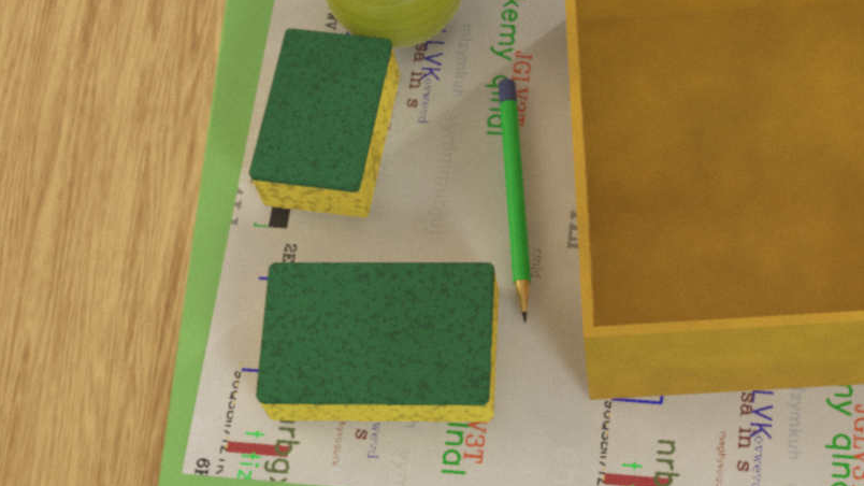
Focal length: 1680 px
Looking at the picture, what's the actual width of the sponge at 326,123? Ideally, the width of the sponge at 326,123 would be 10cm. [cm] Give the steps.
Depth ≈ 89.0 cm
Edges: (265, 108), (386, 135)
Size in the image = √((386 − 265)² + (135 − 108)²) = 124 px
Physical size = depth × size in the image / focal length = 89.0 × 124 / 1680 = 6.6 cm
